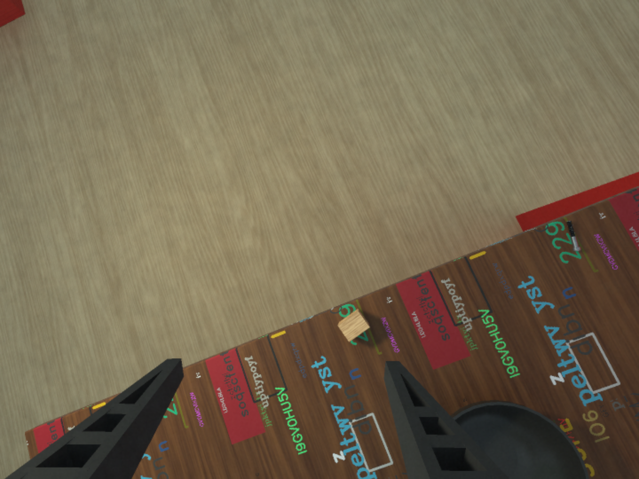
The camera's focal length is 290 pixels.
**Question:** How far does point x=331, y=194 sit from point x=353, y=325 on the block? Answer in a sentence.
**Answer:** My estimate is 30.5 inches.

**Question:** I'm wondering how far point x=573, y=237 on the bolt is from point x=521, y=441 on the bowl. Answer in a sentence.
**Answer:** It's about 10.2 inches.

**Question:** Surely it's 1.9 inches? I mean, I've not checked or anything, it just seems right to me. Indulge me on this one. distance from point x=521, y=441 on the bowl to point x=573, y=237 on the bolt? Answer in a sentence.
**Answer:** It comes to 10.2 inches.

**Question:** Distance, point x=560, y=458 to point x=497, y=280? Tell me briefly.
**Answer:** Looks like 8 inches.

